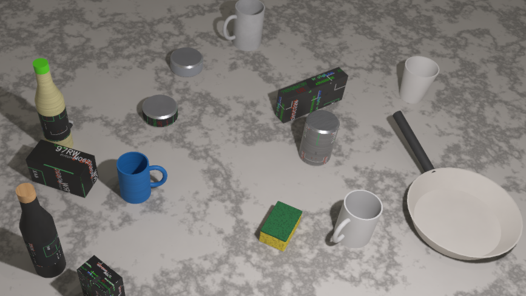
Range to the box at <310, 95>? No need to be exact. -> Seen from the camera, the box at <310, 95> lies at a depth of 140 cm.
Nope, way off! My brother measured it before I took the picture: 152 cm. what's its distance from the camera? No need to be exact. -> The distance from the camera to the box at <310, 95> is 152 cm.
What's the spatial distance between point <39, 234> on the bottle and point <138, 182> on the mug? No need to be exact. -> Measured in 3D, the distance from point <39, 234> on the bottle to point <138, 182> on the mug is 27 cm.
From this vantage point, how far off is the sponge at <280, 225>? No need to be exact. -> Relative to the camera, the sponge at <280, 225> sits at a depth of 129 cm.
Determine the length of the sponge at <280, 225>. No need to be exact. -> The longest visible dimension of the sponge at <280, 225> is 10 cm.
